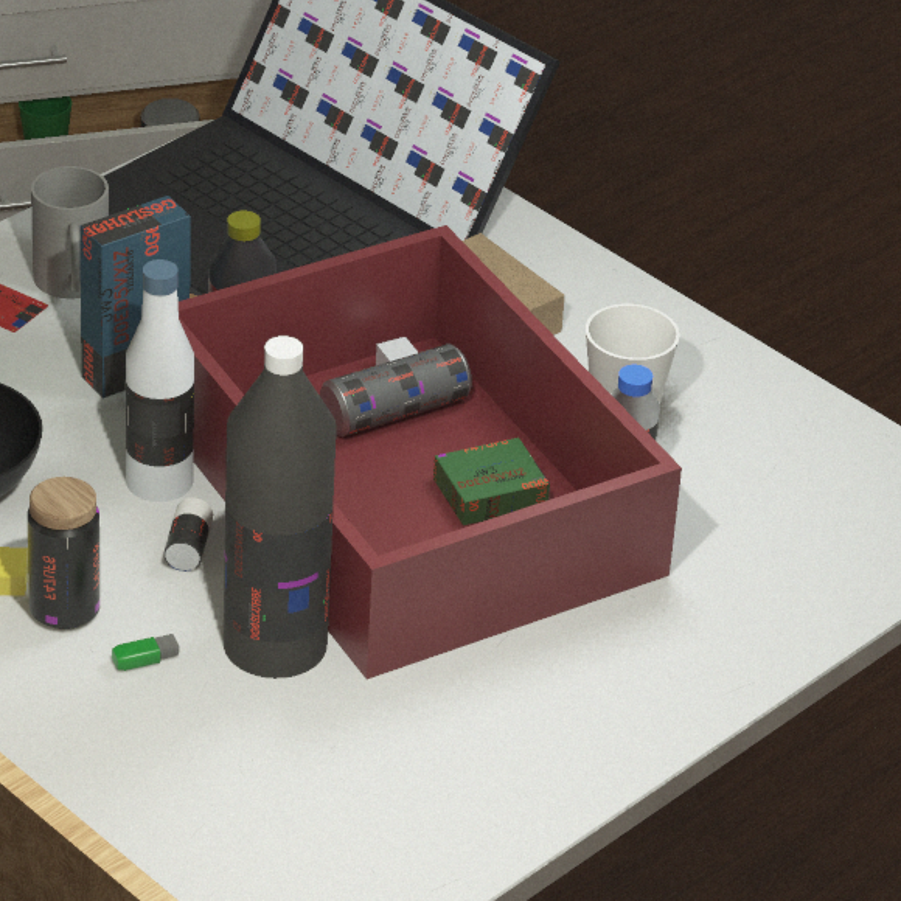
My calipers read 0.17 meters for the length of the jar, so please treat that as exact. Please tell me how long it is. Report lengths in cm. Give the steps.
Physical span = 17.0 cm (from the question)
Answer: 17.0 cm
